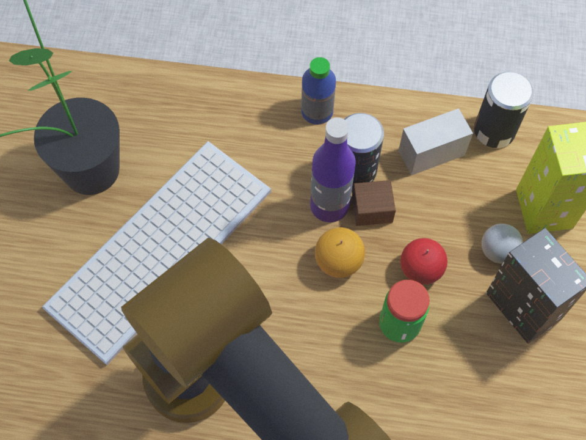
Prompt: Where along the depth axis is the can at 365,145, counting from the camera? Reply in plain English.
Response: 1.3 m from the camera.

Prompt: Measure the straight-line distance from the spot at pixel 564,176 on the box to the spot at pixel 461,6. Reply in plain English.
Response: Looks like 1.28 m.

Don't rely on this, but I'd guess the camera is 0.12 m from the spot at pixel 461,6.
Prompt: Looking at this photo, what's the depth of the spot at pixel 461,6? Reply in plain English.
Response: Depth: 2.39 m.

